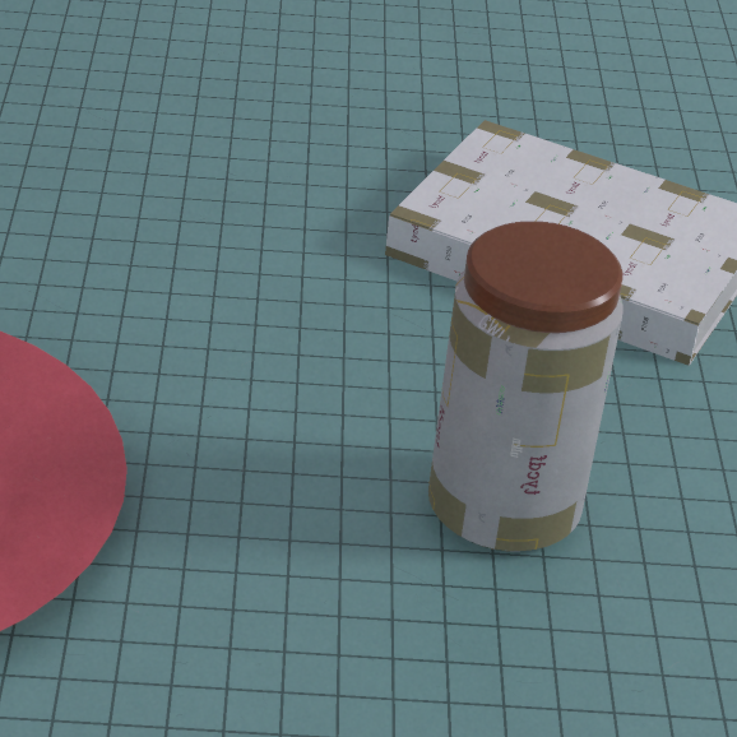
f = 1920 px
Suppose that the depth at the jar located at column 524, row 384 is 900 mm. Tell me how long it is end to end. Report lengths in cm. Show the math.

Distance from the camera ≈ 90.0 cm (as stated)
Endpoints: (490, 547), (554, 223)
Span in pixels = sqrt((554 - 490)^2 + (547 - 223)^2) = 330 px
True span = distance from the camera * span in pixels / focal length = 90.0 * 330 / 1920 = 15.5 cm
